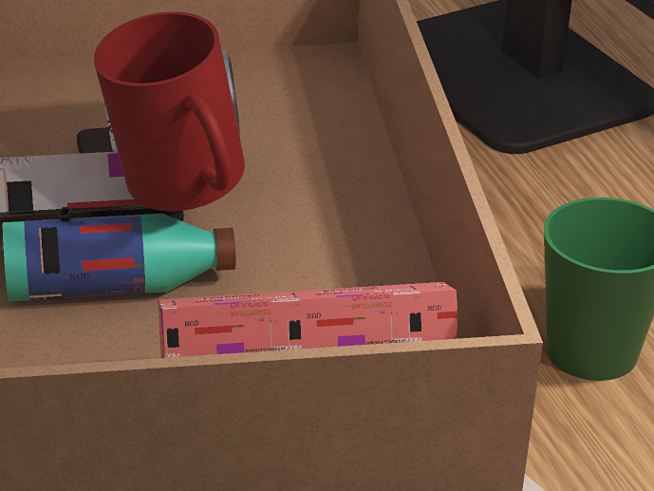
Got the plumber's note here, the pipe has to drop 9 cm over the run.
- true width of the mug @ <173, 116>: 8 cm
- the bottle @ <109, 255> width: 5 cm
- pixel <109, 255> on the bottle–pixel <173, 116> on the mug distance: 12 cm
